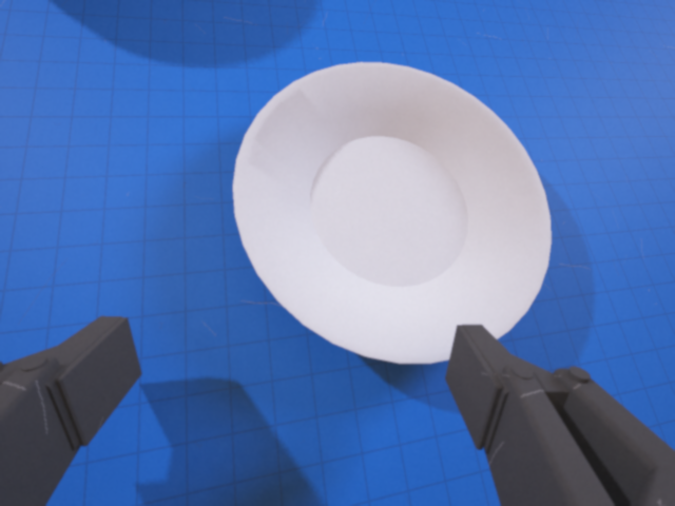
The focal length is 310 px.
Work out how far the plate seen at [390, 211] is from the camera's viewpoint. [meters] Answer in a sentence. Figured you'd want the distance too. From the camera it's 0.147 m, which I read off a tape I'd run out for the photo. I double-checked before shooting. Along the camera's viewing axis, the plate seen at [390, 211] is 0.147 m out.
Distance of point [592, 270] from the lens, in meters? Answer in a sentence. The depth of point [592, 270] is 0.161 m.
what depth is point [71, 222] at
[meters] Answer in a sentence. The range from the camera to point [71, 222] is 0.125 m.
